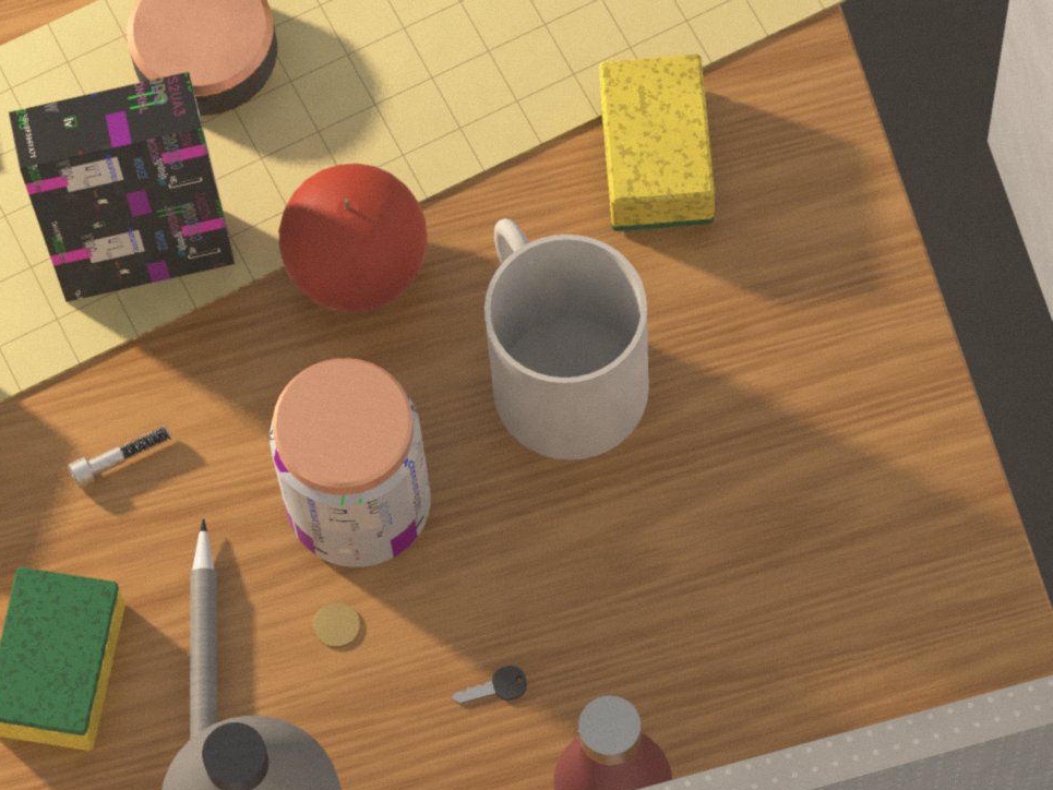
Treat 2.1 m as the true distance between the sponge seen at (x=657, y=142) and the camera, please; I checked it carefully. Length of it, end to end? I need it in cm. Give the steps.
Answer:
Depth ≈ 210.0 cm (your figure)
Opposite edges: (649, 57), (664, 227)
Apparent span = √((664 - 649)² + (227 - 57)²) = 171 px
Focal length ≈ 4080 px
True span = depth × apparent span / focal length = 210.0 × 171 / 4080 = 8.8 cm
